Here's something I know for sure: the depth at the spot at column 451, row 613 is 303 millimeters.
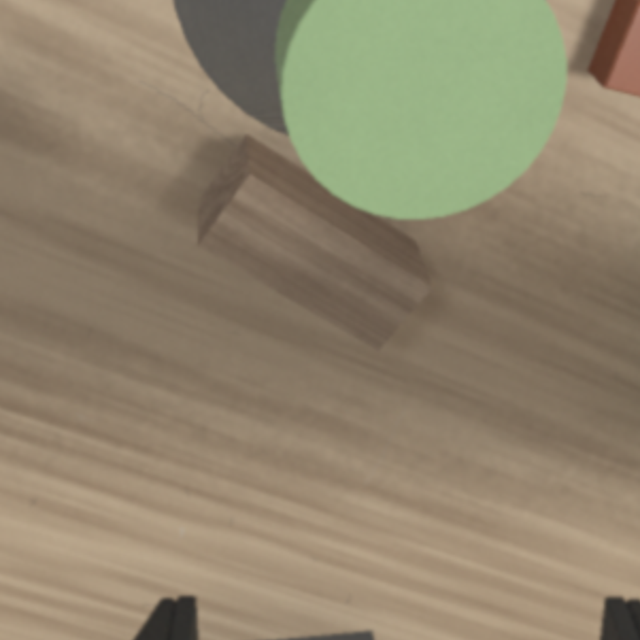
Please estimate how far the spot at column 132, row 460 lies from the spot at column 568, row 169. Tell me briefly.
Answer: It comes to 120 millimeters.
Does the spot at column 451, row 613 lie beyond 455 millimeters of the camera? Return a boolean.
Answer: false
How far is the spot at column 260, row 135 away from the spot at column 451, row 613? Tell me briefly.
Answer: I get 145 millimeters.
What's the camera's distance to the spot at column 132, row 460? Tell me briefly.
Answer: 268 millimeters from the camera.
